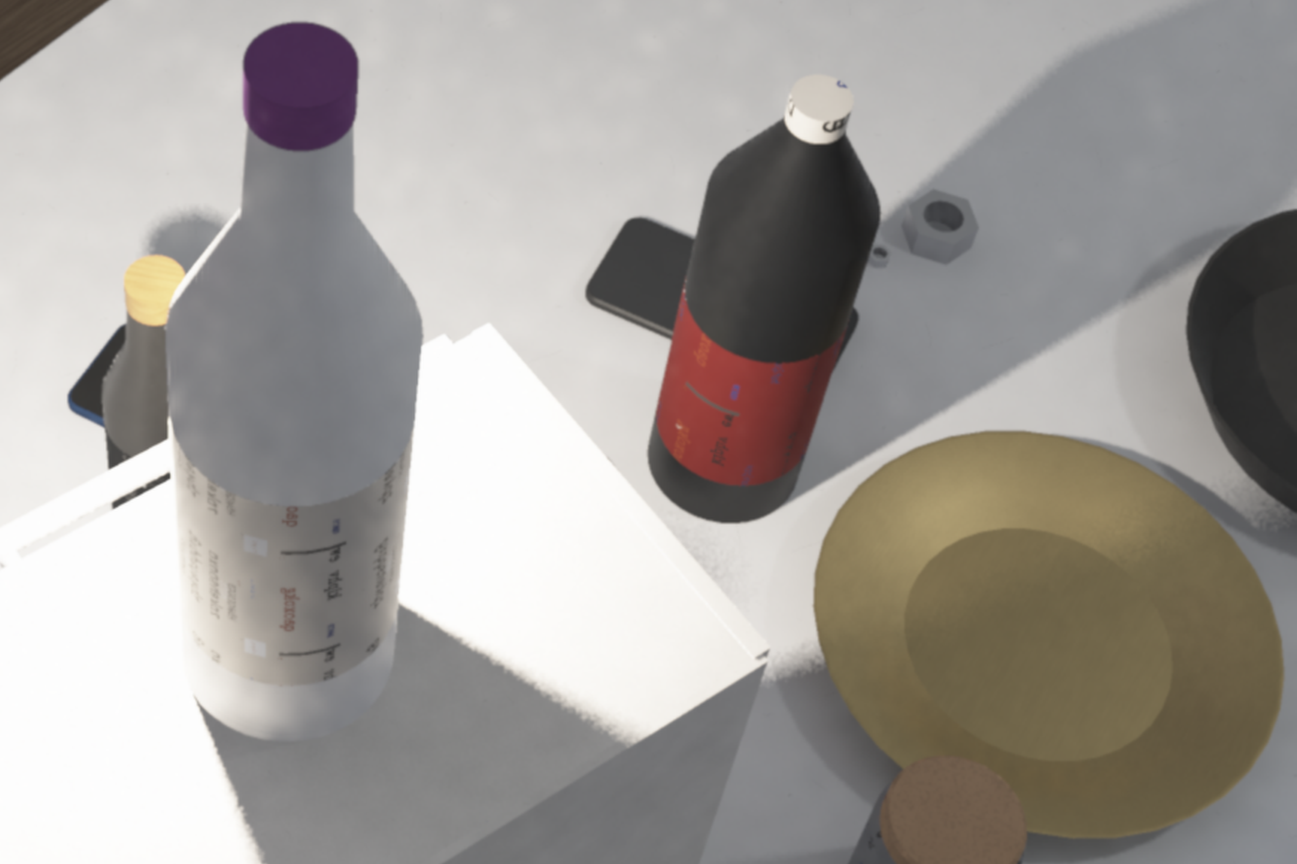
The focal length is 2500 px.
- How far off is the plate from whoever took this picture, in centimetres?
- 138 cm
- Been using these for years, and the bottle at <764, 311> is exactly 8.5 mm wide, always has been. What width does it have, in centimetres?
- I think there's been a mix-up: it looks like 8.5 cm, not 8.5 mm.
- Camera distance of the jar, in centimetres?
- 119.6 cm
